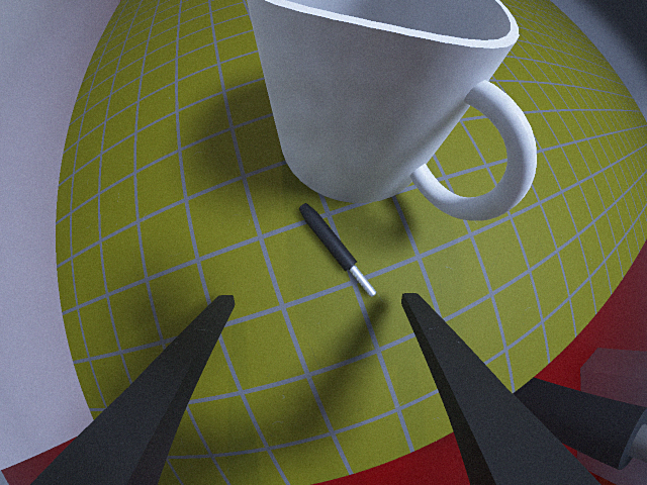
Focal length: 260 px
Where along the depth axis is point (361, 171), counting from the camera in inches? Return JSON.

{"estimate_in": 3.9}

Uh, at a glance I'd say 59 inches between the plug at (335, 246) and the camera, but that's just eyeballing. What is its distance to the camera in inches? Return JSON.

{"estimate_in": 4.9}

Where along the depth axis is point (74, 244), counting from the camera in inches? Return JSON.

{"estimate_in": 5.1}

